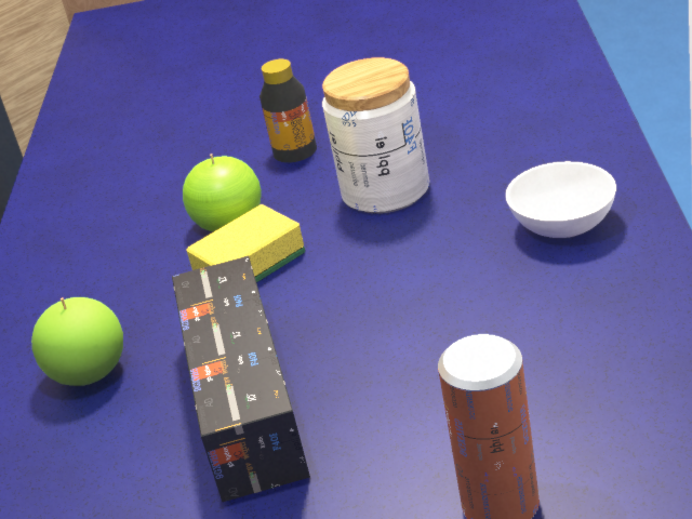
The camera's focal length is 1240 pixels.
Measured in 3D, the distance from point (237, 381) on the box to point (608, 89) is 0.598 metres.
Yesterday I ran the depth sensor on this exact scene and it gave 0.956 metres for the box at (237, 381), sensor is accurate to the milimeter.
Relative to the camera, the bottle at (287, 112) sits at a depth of 1.329 metres.
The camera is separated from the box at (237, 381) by 0.956 metres.
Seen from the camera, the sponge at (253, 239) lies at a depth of 1.184 metres.
